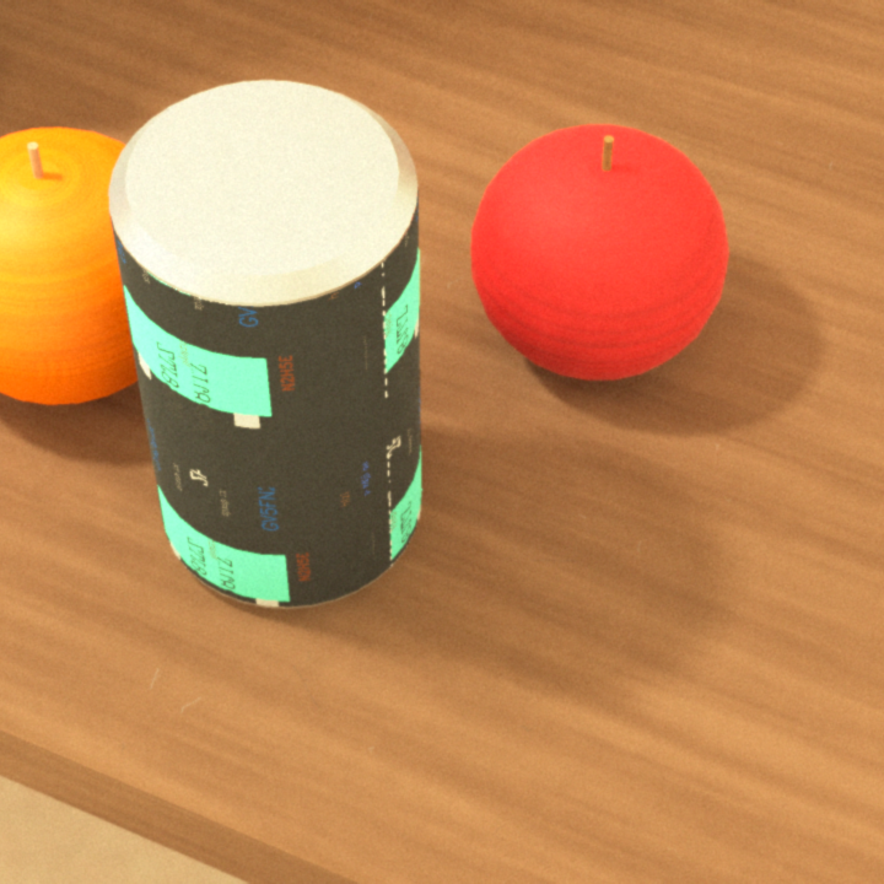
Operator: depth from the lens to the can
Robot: 45.7 cm
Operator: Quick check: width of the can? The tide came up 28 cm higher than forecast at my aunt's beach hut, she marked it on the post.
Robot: 6.3 cm
